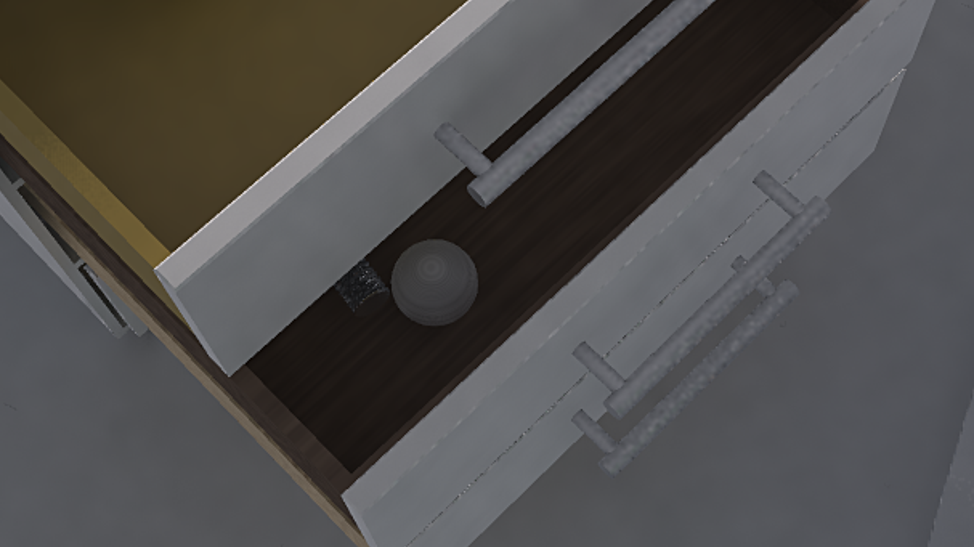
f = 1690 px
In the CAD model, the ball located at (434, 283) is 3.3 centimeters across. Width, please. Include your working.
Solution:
Actual span = 3.3 cm (as stated)
No estimate is needed, so the answer is 3.3 cm.
